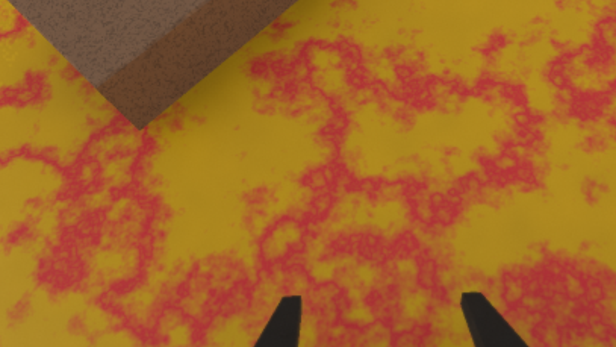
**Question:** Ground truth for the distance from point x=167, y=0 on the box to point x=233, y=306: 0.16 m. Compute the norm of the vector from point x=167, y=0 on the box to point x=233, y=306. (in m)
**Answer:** 0.16

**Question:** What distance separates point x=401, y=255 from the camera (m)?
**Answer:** 0.19

